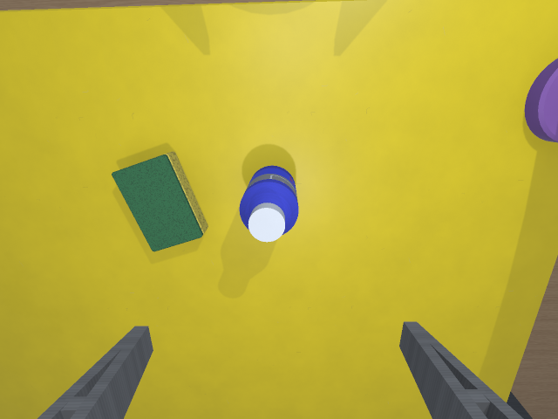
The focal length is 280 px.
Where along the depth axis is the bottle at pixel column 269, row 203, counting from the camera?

about 9.2 inches

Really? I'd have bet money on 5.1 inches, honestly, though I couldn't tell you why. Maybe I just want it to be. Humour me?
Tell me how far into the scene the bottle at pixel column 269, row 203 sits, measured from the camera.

about 9.2 inches

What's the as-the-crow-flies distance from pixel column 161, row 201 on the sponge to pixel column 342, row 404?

about 16.6 inches

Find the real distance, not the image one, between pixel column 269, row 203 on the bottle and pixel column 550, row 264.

about 15.2 inches

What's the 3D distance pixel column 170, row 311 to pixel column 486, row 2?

about 20 inches

